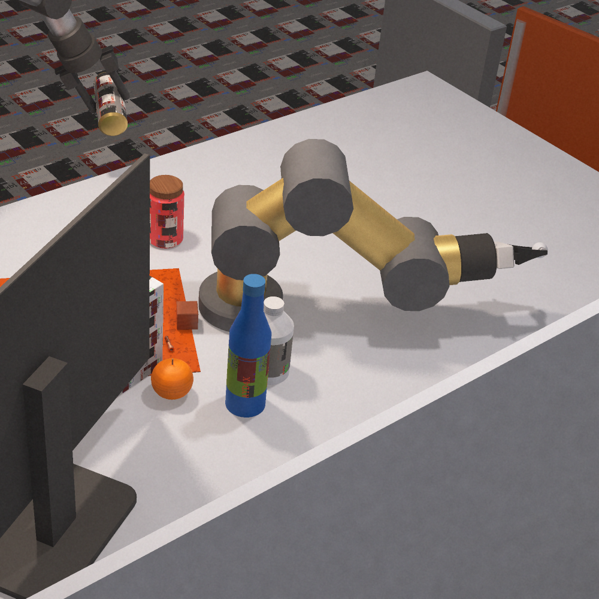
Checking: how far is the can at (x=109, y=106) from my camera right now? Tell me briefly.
Estimated at 2.07 metres.
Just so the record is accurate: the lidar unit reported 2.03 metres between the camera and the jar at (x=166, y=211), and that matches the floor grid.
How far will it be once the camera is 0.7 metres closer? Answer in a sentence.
That would be 1.33 metres.
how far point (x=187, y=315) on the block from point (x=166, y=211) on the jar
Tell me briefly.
0.24 metres
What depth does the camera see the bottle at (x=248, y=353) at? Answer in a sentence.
The depth is 1.68 metres.
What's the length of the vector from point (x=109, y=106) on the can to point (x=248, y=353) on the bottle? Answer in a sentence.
I get 0.71 metres.
